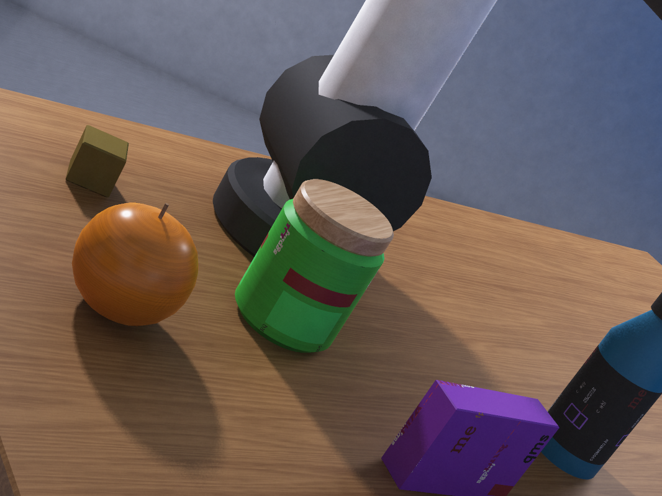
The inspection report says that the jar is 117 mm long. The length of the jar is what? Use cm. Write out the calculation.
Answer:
Actual size ≈ 11.7 cm, as given
No estimate is needed, so the answer is 11.7 cm.
